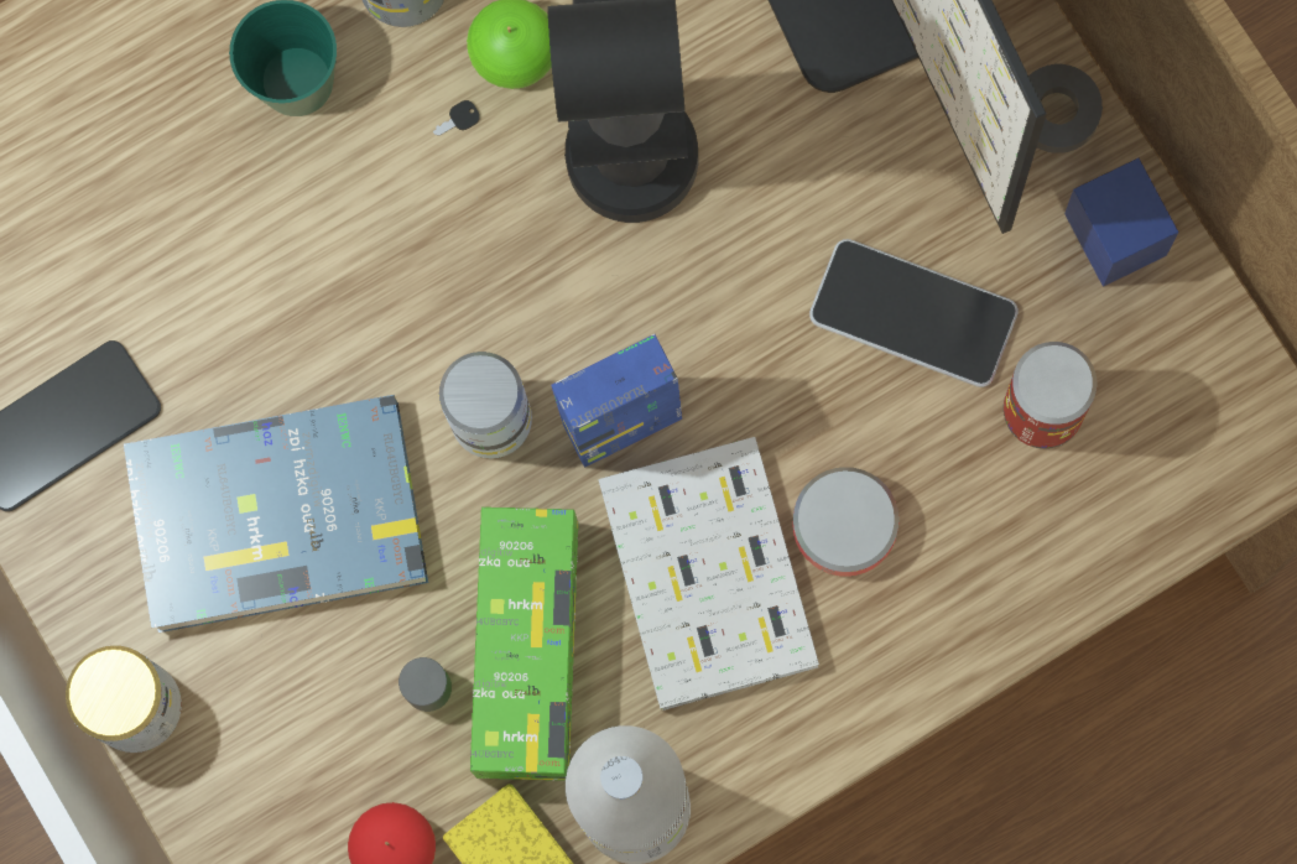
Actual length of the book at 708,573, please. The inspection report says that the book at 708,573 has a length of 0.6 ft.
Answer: 0.6 ft
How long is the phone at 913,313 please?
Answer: 0.5 ft
